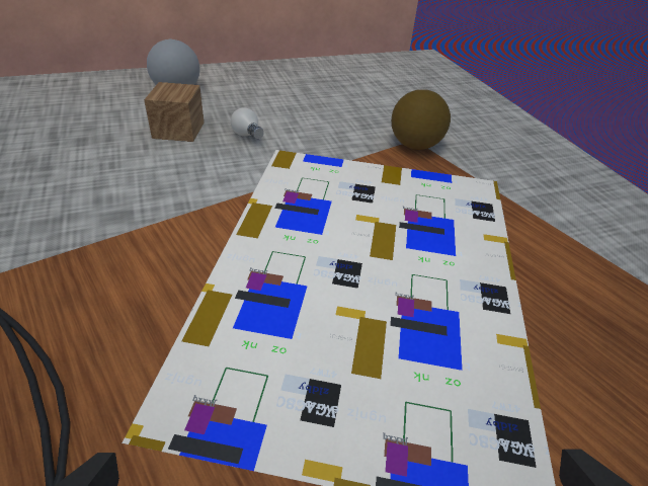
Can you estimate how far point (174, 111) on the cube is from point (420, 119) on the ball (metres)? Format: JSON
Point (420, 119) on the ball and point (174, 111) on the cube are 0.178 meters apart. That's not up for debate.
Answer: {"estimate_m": 0.178}
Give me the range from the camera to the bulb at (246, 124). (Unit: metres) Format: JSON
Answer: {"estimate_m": 0.351}
